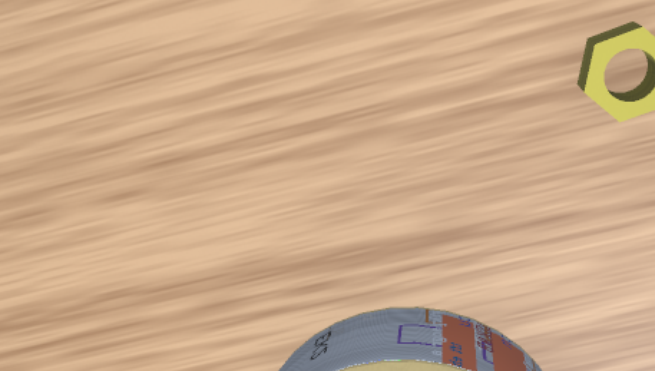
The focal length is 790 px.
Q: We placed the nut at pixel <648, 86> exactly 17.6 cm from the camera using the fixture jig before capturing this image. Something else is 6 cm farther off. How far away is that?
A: 23.6 cm.
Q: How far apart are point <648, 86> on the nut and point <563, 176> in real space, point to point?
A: 3 cm.
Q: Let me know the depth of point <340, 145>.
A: 19.8 cm.
